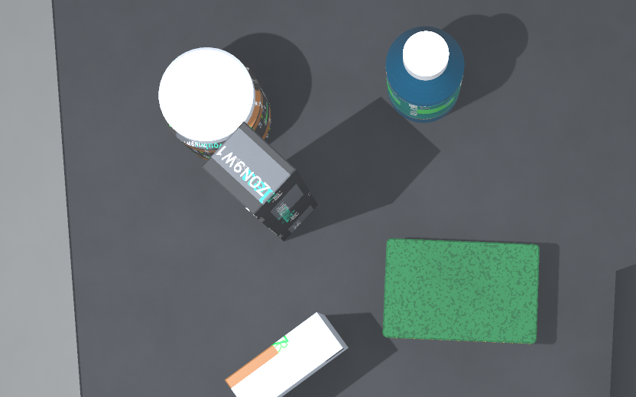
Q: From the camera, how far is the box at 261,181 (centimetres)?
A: 76.4
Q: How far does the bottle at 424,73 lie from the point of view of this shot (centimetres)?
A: 85
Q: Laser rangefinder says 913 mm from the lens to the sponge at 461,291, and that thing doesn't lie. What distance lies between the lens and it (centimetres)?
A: 91.3
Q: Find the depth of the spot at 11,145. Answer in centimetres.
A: 159.8
